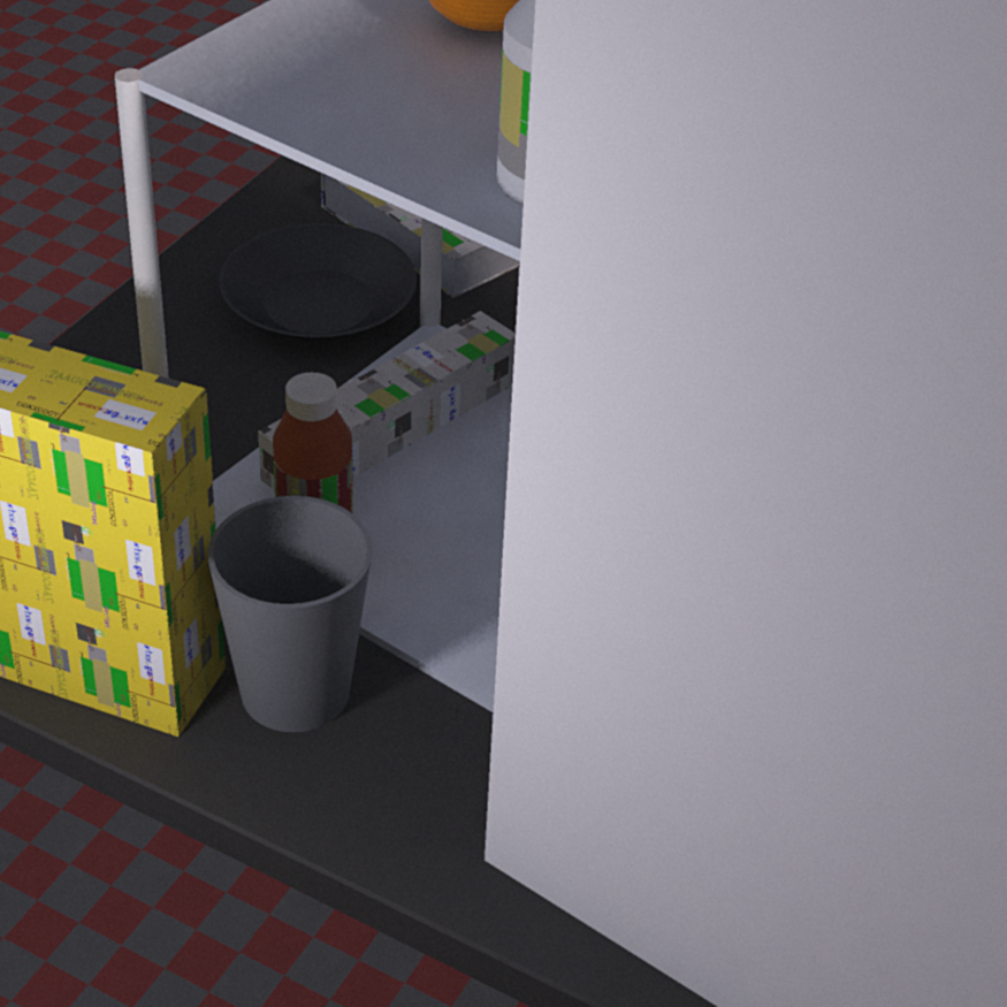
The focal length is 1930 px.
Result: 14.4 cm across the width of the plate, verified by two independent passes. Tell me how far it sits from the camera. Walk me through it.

True span ≈ 14.4 cm (your figure)
Edge pixels: (219, 281), (416, 281)
Span in pixels = 416 − 219 = 197 px
Depth = focal length × true span / span in pixels = 1930 × 14.4 / 197 = 141.1 cm
